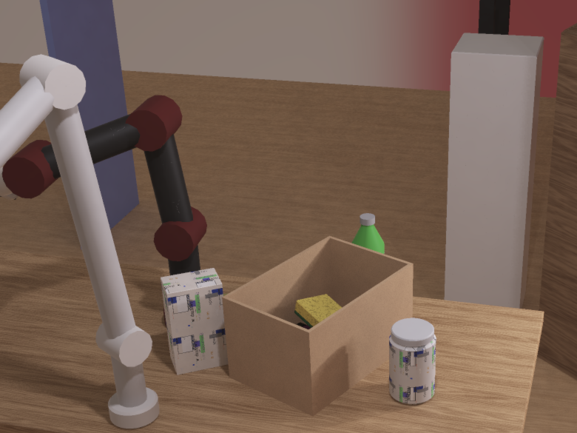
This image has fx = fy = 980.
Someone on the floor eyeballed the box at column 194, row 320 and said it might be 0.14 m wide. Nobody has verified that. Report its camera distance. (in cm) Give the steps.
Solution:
Real span ≈ 10.2 cm
Endpoints: (167, 325), (223, 318)
Apparent span = √((223 − 167)² + (325 − 318)²) = 56 px
Distance from the camera = focal length × real span ÷ apparent span = 980 × 10.2 ÷ 56 = 178.5 cm
